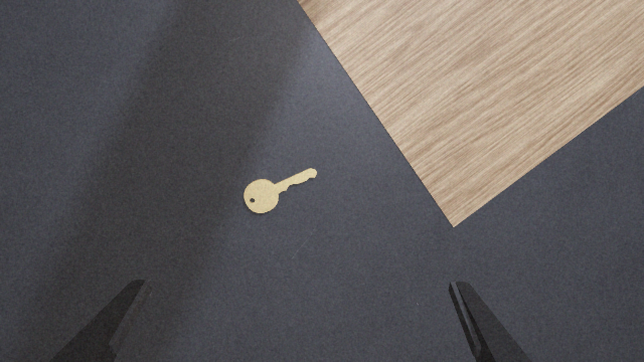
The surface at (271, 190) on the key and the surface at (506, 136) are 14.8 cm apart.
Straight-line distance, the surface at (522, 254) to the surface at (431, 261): 6.3 cm.
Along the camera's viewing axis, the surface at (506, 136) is 25.2 cm out.
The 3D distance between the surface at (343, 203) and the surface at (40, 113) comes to 17.4 cm.
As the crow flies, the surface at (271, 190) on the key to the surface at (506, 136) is 14.8 cm.
